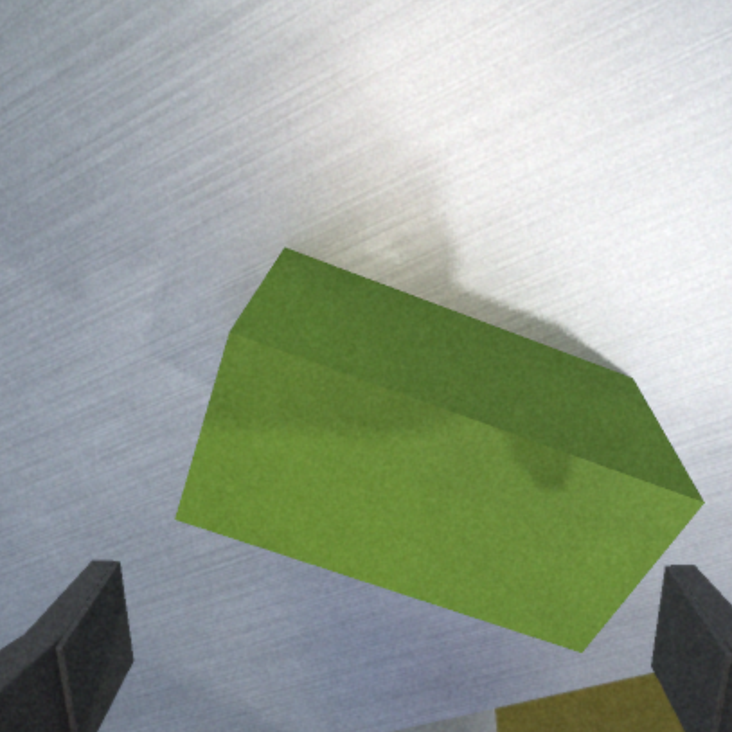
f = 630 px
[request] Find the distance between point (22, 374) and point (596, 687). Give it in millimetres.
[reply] 1312
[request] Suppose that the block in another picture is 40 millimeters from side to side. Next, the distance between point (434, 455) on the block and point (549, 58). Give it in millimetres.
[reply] 99
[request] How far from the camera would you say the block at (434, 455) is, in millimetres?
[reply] 139
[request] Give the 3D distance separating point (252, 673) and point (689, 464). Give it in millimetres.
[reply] 193
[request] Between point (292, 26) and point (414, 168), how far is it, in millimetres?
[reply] 45
